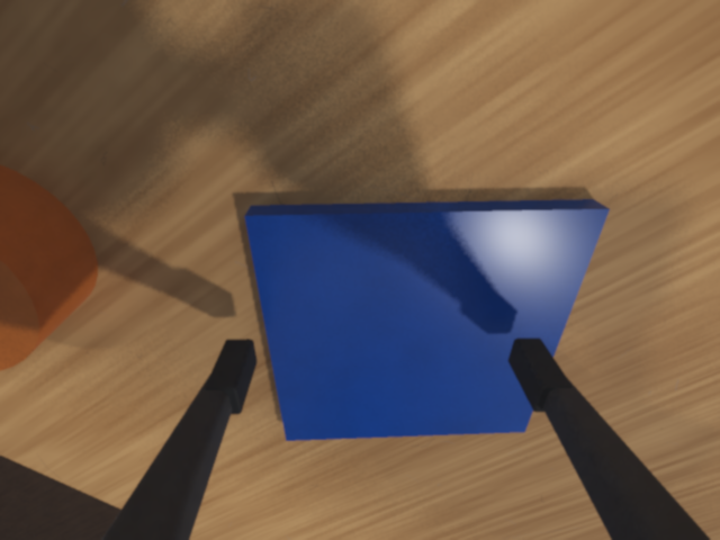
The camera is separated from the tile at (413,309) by 11.6 cm.
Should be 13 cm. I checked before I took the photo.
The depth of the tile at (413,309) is 13 cm.
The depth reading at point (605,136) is 10.9 cm.
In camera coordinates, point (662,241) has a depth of 12.9 cm.
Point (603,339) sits 15.3 cm from the camera.
